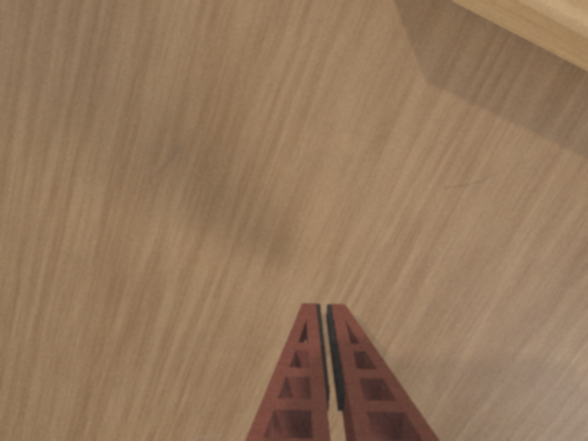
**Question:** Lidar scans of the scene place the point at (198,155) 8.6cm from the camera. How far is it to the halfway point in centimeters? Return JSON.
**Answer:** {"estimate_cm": 4.3}

